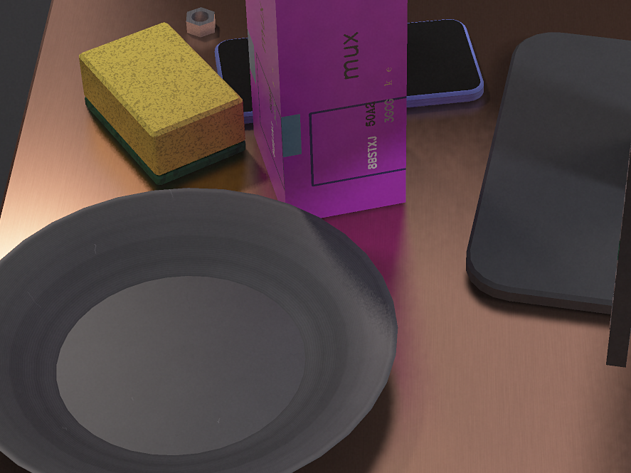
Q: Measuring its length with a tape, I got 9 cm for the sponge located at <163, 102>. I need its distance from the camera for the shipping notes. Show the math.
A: Real span ≈ 9.0 cm (your figure)
Opposite edges: (110, 42), (217, 161)
Apparent span = √((217 - 110)² + (161 - 42)²) = 160 px
Focal length ≈ 1900 px
Depth = focal length × real span / apparent span = 1900 × 9.0 / 160 = 106.9 cm
